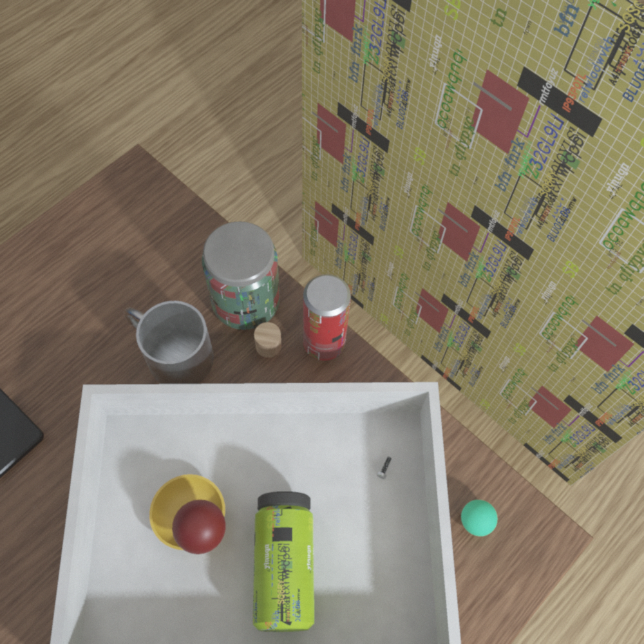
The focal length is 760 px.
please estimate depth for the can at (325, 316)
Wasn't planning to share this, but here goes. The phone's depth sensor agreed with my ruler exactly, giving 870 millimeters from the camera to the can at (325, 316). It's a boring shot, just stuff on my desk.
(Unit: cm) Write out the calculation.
Distance from the camera = 87.0 cm (from the question)
So the depth is 87.0 cm.
